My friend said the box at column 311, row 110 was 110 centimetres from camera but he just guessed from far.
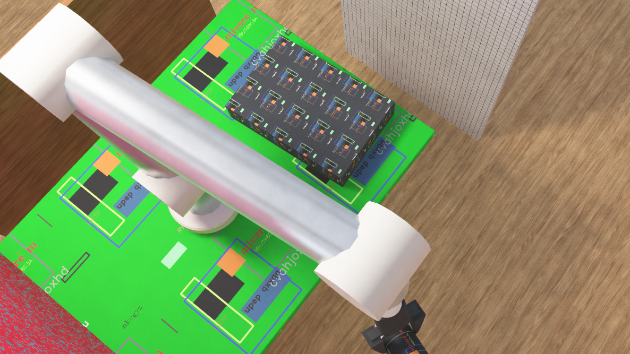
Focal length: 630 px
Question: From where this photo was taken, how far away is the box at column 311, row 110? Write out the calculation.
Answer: Physical span ≈ 29.1 cm
Opposite edges: (252, 71), (370, 146)
Span in pixels = sqrt((370 - 252)^2 + (146 - 71)^2) = 140 px
Depth = focal length * physical span / span in pixels = 630 * 29.1 / 140 = 130.9 cm
